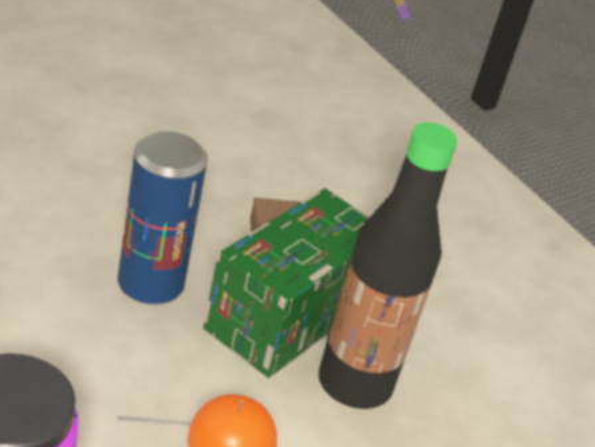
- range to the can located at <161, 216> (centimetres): 87.7
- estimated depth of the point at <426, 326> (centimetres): 98
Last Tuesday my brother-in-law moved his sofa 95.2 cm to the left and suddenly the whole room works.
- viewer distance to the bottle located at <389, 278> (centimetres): 81.5
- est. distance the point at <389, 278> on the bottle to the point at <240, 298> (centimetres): 12.6
